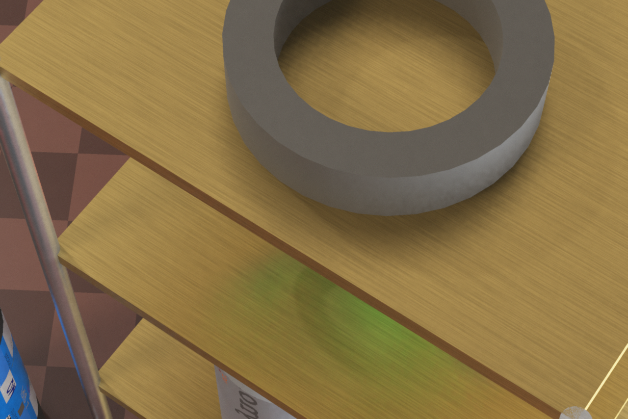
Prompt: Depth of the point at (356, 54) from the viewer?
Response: about 531 mm

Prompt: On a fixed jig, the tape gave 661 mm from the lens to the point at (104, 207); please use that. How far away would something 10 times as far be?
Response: 6610 mm

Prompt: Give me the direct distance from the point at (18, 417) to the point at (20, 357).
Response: about 33 mm

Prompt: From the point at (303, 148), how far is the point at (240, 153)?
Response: about 35 mm

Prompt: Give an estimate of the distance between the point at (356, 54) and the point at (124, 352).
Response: about 300 mm

